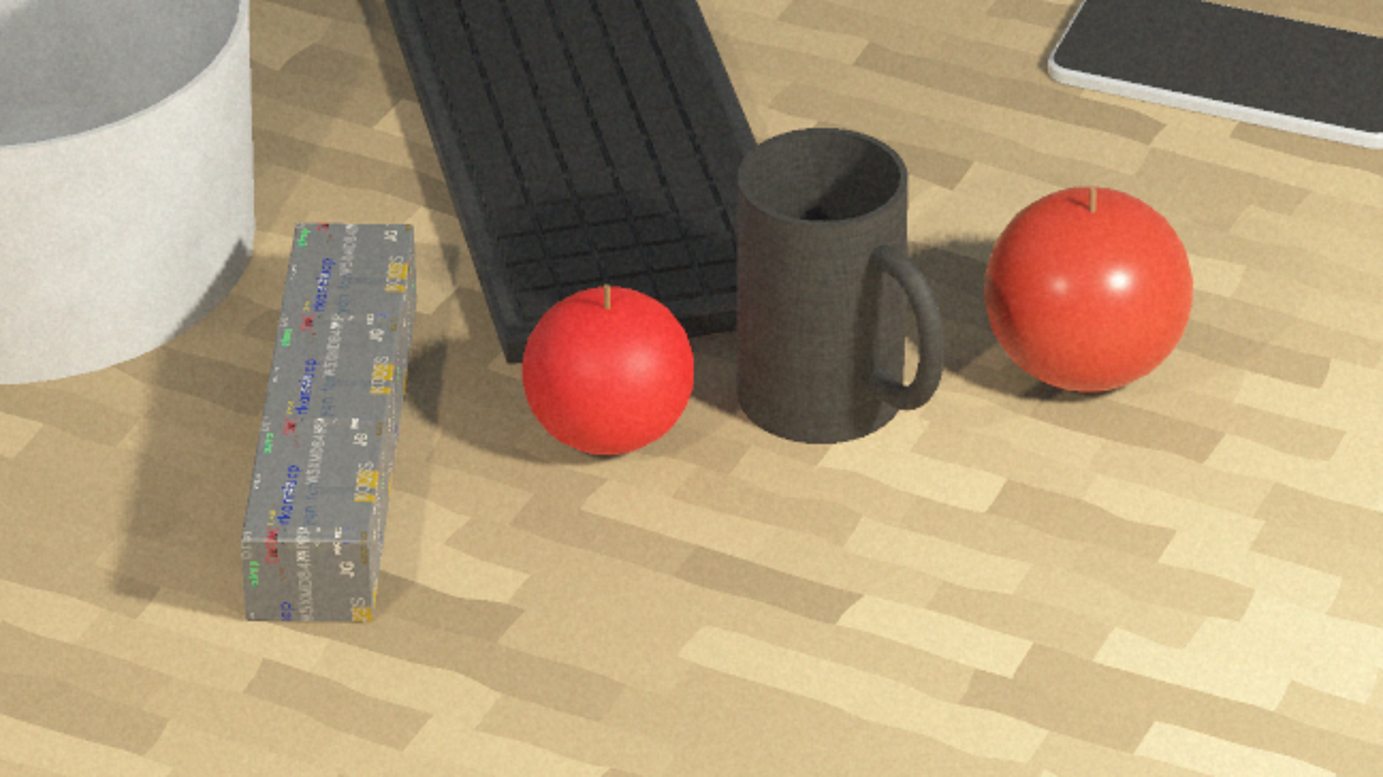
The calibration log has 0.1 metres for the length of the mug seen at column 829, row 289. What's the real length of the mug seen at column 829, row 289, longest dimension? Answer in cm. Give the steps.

Real span ≈ 10.0 cm, as given
No estimate is needed, so the answer is 10.0 cm.
